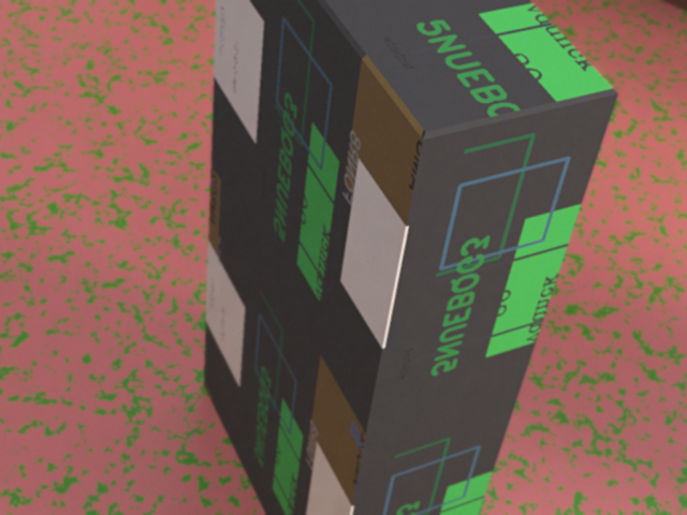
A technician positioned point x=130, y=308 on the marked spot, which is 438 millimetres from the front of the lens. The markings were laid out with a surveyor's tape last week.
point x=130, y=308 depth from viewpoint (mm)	438
